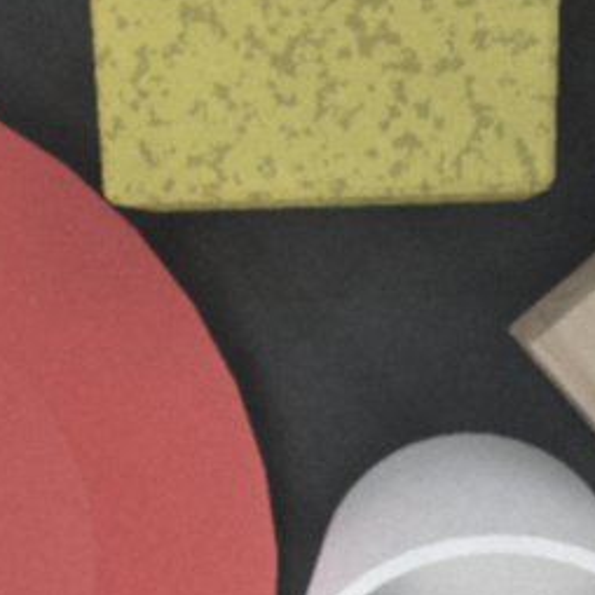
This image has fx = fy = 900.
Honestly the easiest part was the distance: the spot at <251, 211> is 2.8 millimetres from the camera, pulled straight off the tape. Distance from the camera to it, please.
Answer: I think there's been a mix-up: it looks like 237 millimetres, not 2.8 millimetres.
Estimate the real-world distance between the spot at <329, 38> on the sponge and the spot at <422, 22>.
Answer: around 19 millimetres
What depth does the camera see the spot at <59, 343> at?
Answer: around 236 millimetres
